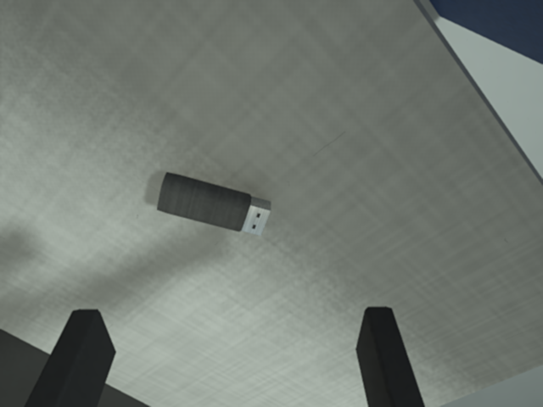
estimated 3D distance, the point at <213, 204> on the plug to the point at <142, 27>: 7.7 centimeters
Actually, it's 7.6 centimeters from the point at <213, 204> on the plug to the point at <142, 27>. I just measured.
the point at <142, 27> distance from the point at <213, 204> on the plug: 7.6 centimeters
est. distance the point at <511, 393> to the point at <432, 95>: 182.2 centimeters
